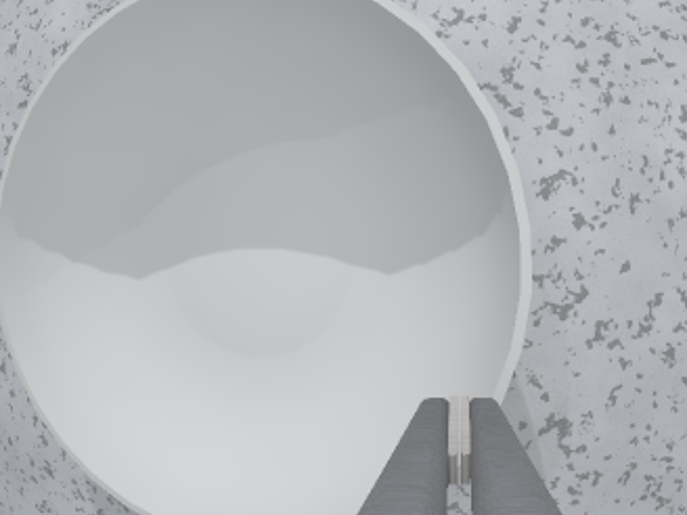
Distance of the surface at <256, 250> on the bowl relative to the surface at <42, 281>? Approximately 8.8 cm.
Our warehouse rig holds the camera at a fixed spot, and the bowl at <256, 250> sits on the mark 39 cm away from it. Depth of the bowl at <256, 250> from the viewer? 39 cm.
